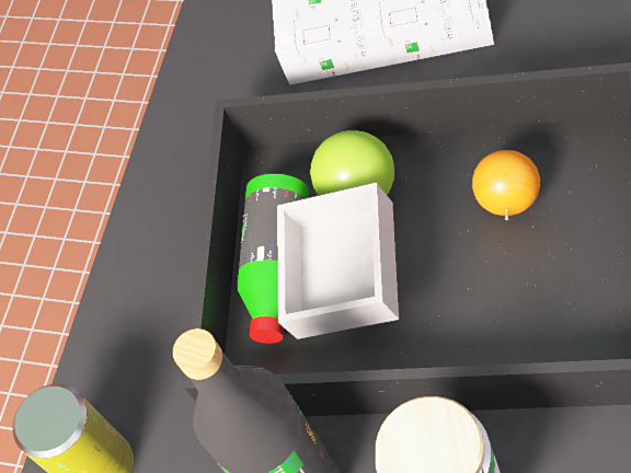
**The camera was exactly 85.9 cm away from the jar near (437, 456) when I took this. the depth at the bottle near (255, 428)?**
84 cm

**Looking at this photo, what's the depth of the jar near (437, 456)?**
85.9 cm

